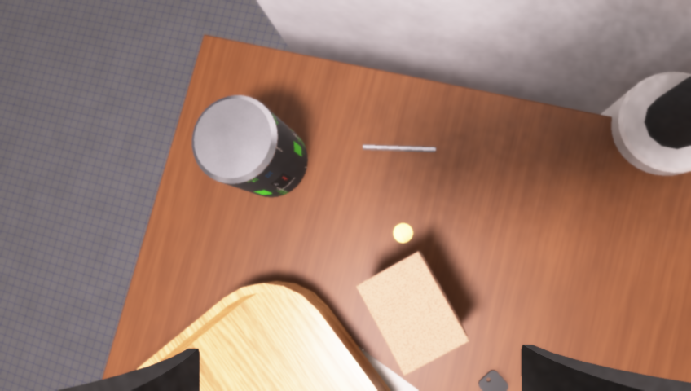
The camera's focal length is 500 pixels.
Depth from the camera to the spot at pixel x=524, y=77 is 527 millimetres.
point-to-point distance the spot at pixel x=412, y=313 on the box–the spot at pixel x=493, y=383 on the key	101 millimetres
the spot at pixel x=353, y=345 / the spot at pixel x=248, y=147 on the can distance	159 millimetres
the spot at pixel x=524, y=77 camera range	527 millimetres
